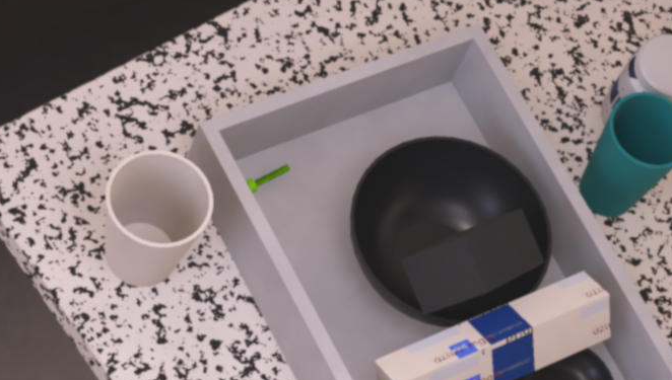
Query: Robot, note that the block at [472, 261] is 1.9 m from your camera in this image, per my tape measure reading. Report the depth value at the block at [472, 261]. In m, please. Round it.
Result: The stated value is 1.9 m.
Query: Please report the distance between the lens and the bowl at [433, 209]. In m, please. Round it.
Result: 2.1 m.
